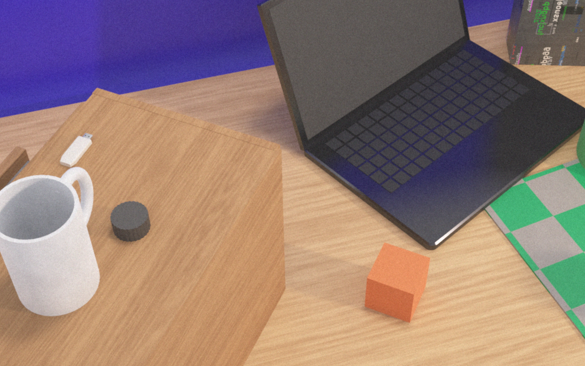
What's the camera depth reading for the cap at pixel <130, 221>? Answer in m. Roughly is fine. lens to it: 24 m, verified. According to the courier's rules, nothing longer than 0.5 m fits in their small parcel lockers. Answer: 24 m can't be right. It looks like about 0.74 m.
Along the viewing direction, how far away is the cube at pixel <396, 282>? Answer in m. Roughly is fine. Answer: 0.92 m.
